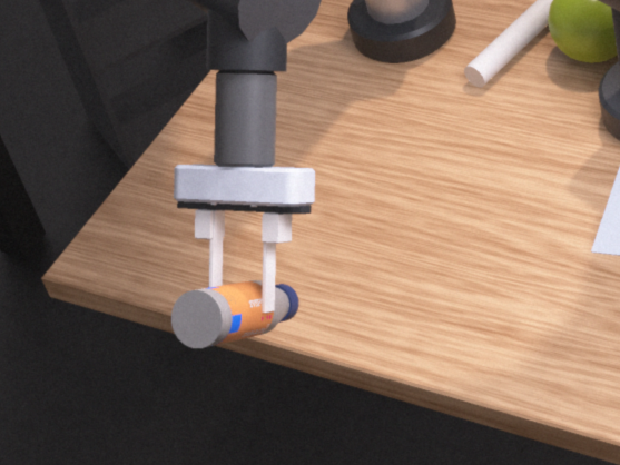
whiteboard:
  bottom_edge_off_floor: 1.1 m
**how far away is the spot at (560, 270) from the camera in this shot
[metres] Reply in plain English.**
The depth is 1.45 m.

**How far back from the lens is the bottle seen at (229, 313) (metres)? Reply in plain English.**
Approximately 1.28 m.

